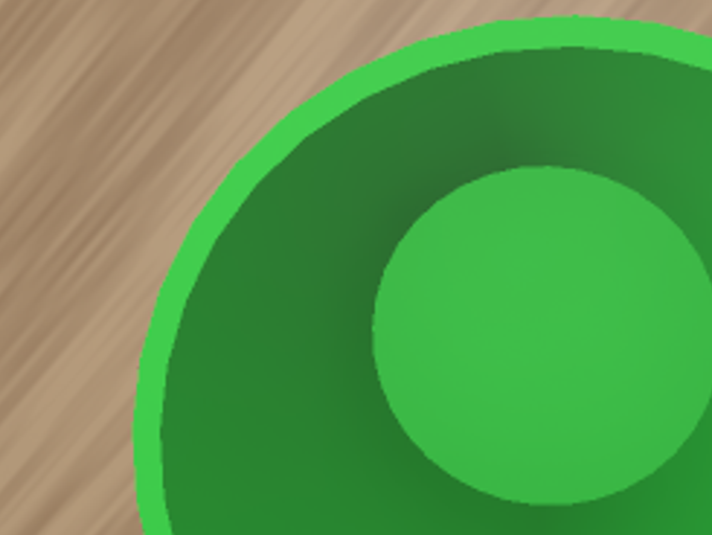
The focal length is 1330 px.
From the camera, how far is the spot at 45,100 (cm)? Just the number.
23
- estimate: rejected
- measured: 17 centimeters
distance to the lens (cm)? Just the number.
17
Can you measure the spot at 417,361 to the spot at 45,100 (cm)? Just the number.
6
